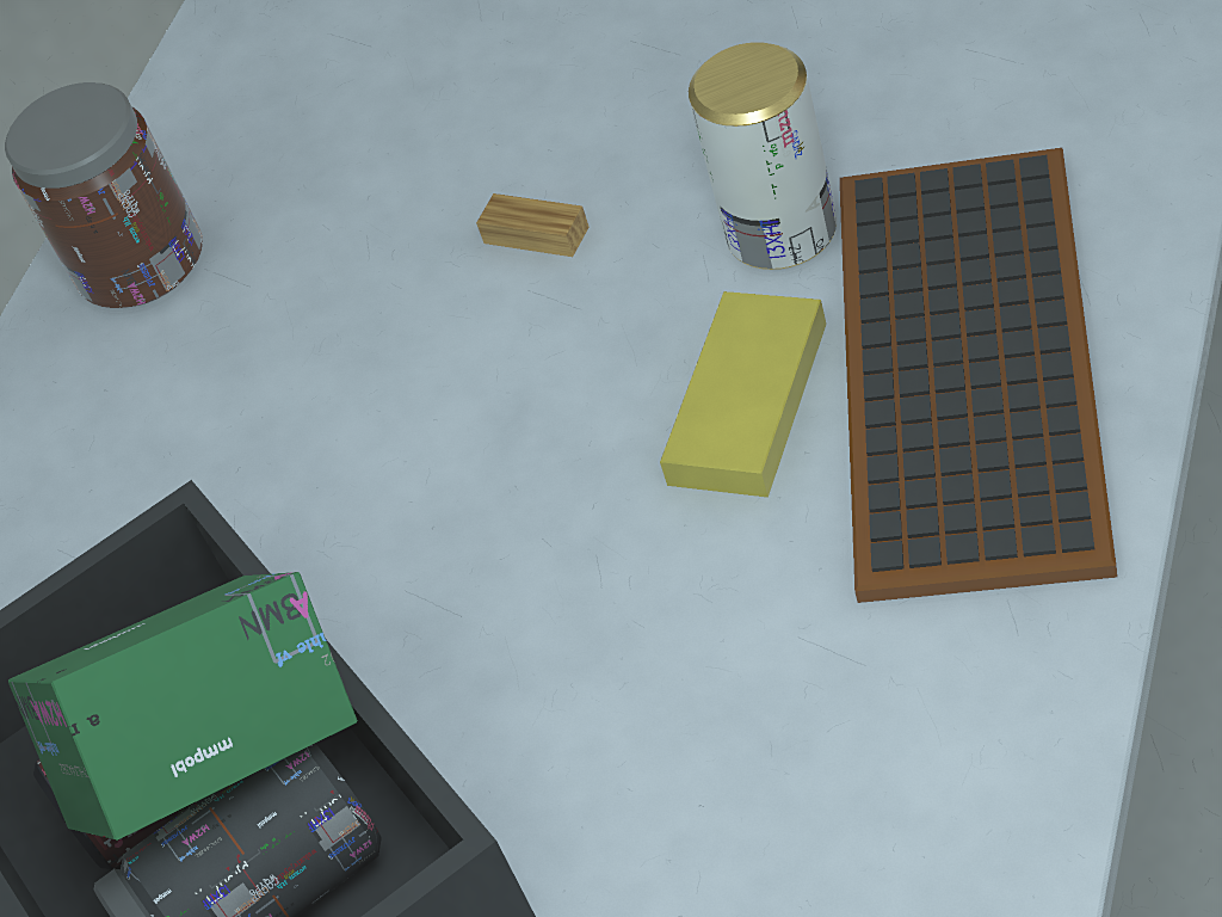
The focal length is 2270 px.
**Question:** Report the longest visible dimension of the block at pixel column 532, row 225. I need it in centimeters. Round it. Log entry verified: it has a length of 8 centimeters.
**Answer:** 8 centimeters

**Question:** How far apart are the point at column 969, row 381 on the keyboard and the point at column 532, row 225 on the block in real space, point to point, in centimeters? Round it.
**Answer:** 36 centimeters

